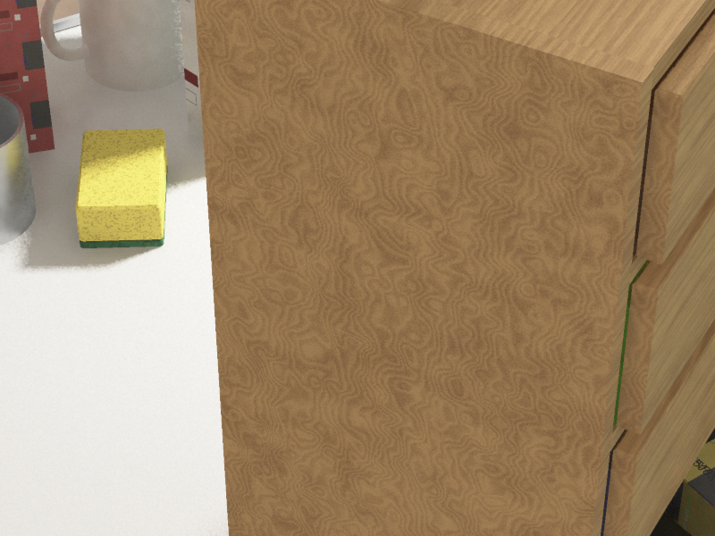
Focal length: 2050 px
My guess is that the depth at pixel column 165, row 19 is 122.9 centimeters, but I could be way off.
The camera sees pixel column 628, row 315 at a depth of 89.7 centimeters.
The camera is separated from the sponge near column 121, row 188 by 152.2 centimeters.
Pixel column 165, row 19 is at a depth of 164.7 centimeters.
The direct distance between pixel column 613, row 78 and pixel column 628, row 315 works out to 13.8 centimeters.
